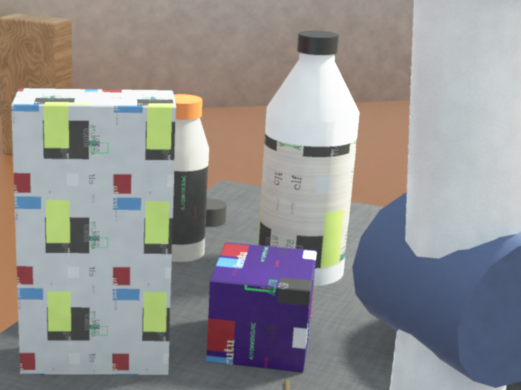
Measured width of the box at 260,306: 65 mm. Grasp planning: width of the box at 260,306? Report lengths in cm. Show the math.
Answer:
True span = 6.5 cm, as given
Answer: 6.5 cm
